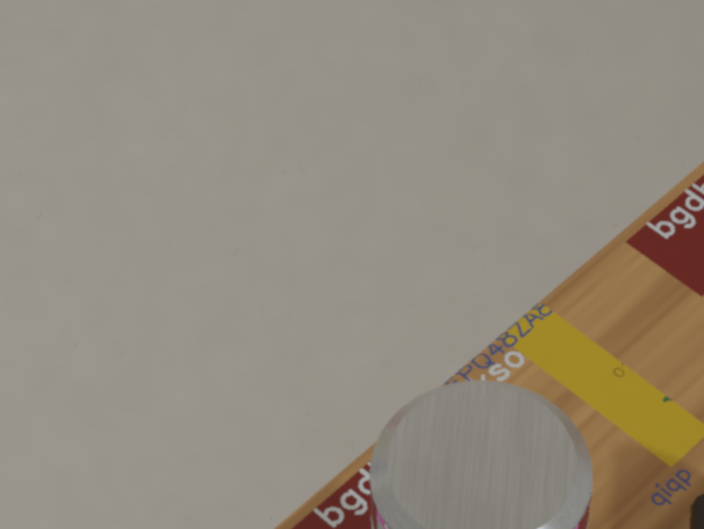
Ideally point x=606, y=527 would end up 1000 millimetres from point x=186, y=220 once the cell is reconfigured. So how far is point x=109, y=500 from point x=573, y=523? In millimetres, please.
1205
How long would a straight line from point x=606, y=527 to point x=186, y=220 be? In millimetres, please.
1217
